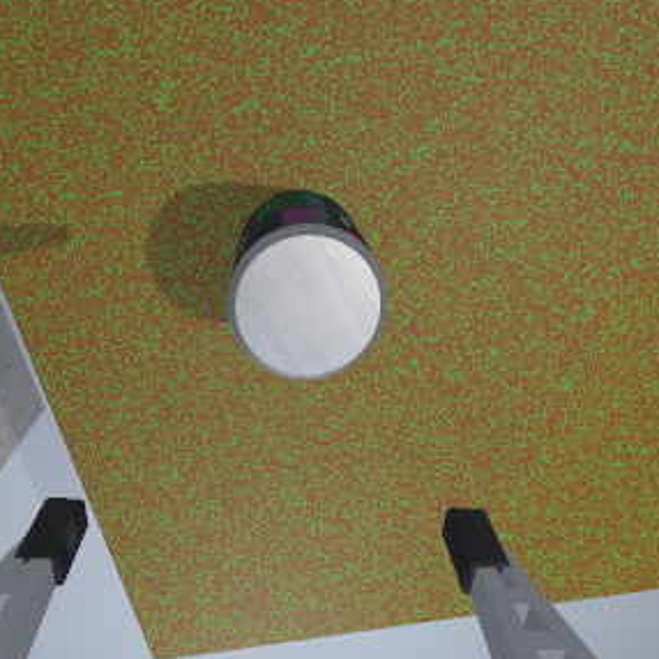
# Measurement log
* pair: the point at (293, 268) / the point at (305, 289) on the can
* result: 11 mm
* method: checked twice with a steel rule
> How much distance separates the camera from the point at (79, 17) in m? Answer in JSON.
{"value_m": 0.34}
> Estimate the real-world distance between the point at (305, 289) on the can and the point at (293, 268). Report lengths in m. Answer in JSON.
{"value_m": 0.011}
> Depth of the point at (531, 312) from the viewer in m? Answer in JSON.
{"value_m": 0.42}
